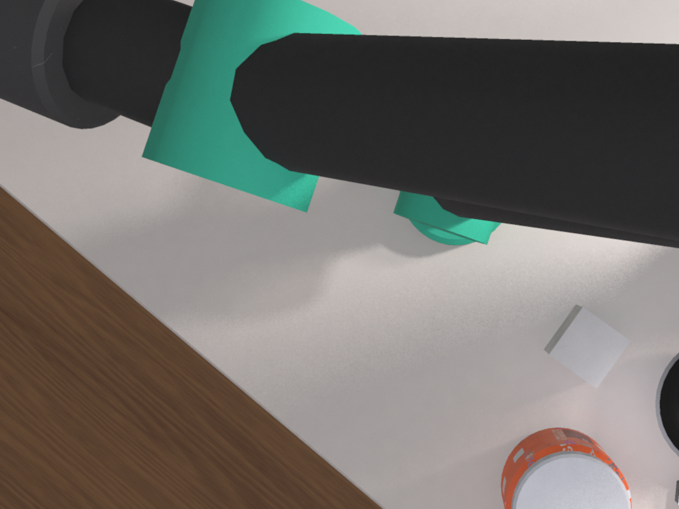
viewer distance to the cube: 29.1 inches
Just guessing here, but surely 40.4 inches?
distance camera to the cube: 29.1 inches
